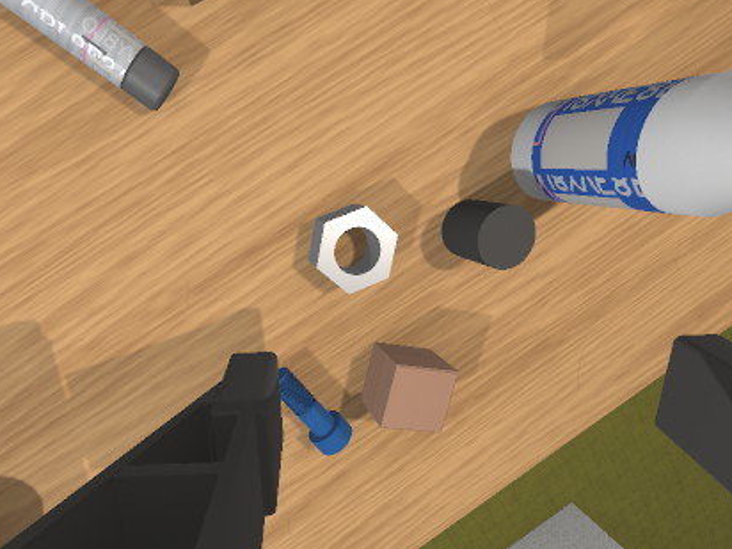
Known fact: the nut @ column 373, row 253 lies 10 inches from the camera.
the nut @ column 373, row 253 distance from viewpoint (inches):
10
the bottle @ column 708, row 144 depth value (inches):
7.3
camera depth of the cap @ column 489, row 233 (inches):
9.6
